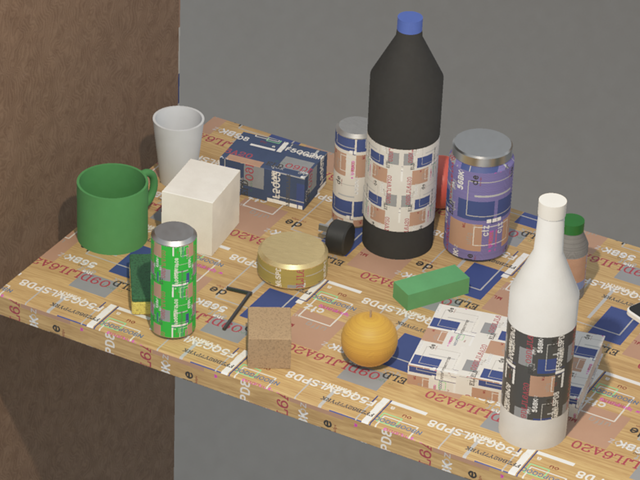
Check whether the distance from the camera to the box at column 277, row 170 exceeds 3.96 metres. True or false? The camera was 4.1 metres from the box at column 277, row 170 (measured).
True.
